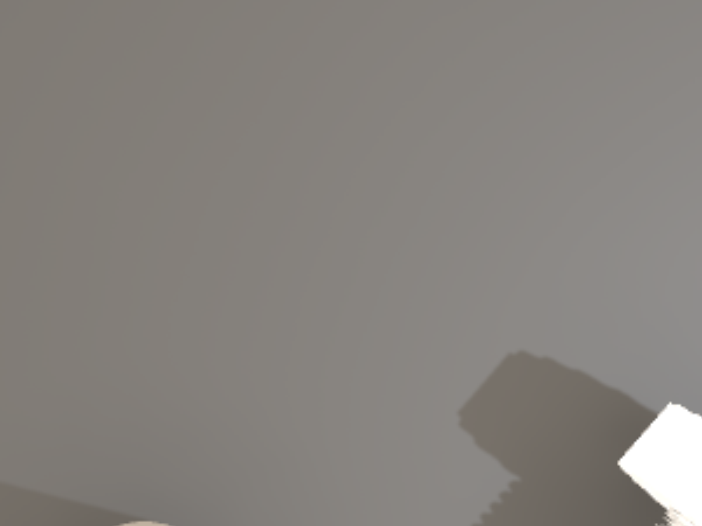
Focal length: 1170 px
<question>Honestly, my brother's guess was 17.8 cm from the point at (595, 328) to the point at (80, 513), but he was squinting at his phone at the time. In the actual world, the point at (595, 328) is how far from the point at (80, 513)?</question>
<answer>Approximately 12.8 cm</answer>
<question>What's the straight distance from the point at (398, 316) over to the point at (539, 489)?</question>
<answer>Approximately 5.3 cm</answer>
